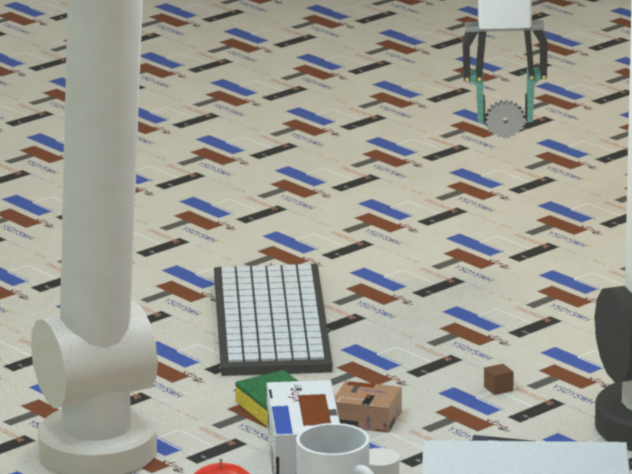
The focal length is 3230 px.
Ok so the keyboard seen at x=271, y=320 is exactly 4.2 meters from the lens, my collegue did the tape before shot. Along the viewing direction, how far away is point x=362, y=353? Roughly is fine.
4.1 meters
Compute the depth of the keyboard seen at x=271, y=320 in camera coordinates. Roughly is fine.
4.2 meters
